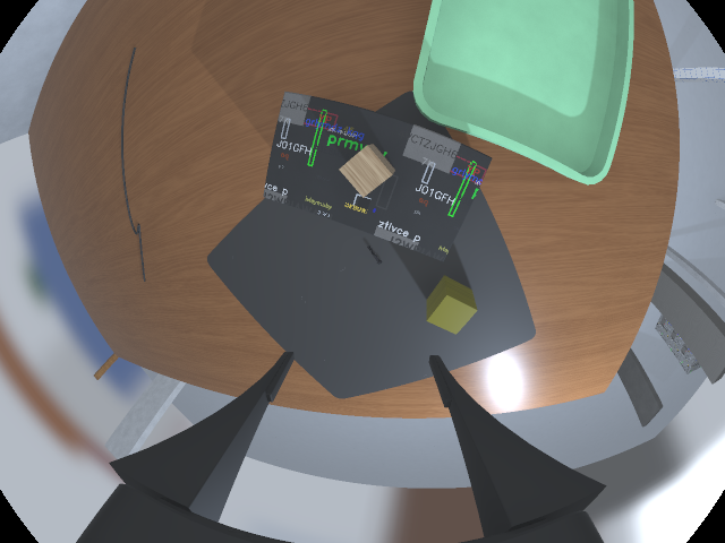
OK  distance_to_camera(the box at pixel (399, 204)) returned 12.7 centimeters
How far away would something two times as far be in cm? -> 25.4
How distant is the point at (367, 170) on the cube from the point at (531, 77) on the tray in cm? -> 13.2
